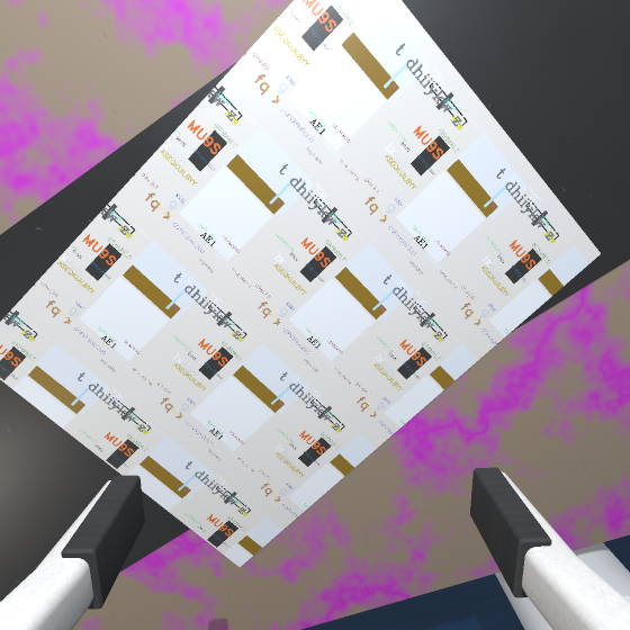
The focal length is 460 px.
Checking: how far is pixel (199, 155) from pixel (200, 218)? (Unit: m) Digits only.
0.032
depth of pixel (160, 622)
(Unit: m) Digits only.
0.314
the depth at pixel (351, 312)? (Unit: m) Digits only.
0.264
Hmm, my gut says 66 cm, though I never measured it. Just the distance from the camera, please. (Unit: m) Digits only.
0.264
